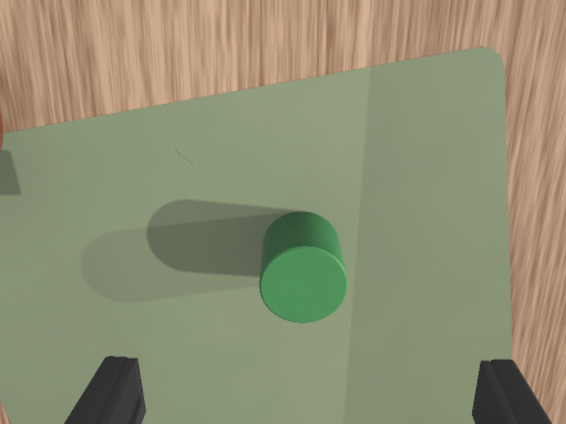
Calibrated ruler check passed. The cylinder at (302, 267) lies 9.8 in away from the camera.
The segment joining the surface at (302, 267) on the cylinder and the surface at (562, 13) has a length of 6.6 in.
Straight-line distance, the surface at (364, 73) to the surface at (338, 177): 2.1 in.
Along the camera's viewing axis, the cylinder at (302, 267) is 9.8 in out.
